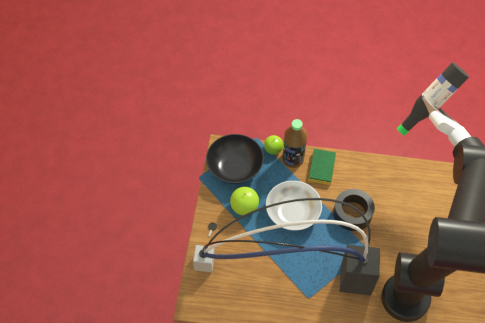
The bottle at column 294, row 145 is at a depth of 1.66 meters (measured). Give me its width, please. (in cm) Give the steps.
Depth = 166.0 cm (given)
Edges: (283, 142), (305, 144)
Size in pixels = sqrt((305 - 283)^2 + (144 - 142)^2) = 22 px
Focal length ≈ 690 px
Real size = depth * size in pixels / focal length = 166.0 * 22 / 690 = 5.3 cm
